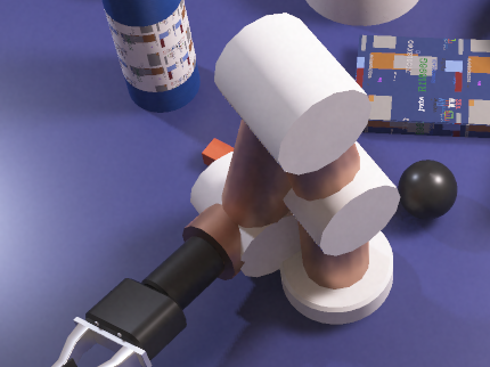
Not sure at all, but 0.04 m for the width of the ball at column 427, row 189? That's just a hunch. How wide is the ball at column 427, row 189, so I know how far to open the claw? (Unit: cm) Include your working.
Distance from the camera ≈ 132.9 cm
Opposite edges: (406, 210), (447, 169)
Span in the image = √((447 - 406)² + (210 - 169)²) = 58 px
Focal length ≈ 1210 px
Real span = distance from the camera · span in the image / focal length = 132.9 · 58 / 1210 = 6.4 cm
